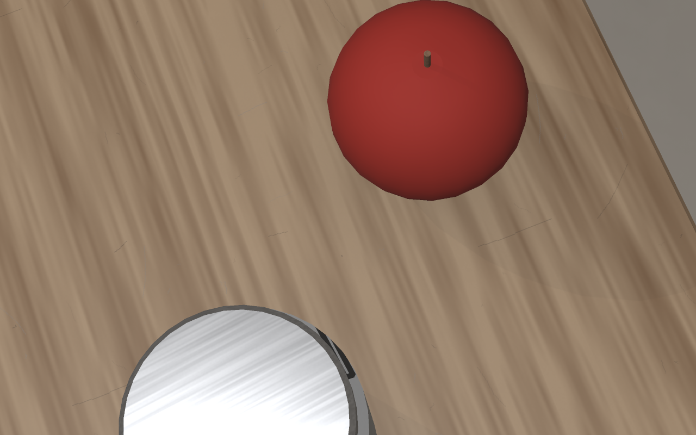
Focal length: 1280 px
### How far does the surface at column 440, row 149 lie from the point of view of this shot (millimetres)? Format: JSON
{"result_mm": 480}

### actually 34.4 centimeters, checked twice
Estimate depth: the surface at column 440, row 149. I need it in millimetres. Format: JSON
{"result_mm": 344}

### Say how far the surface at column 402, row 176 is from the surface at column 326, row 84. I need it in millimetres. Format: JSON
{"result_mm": 61}

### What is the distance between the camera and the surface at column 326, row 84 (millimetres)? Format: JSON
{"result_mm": 399}

